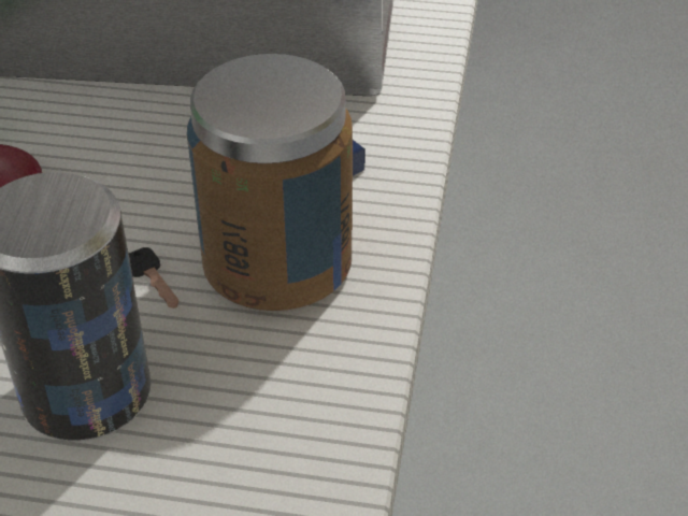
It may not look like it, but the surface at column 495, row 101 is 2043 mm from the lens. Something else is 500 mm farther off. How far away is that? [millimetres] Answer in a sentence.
It works out to 2543 mm.
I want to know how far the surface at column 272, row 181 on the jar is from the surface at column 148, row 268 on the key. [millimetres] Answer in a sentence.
Between the surface at column 272, row 181 on the jar and the surface at column 148, row 268 on the key, the distance is 125 mm.
